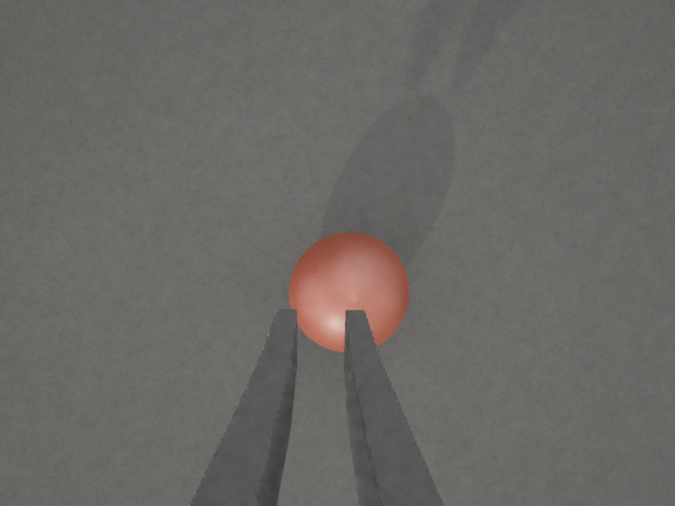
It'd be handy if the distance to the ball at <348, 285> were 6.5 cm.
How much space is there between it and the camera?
About 13.4 cm
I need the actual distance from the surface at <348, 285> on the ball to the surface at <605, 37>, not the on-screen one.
About 14.2 cm
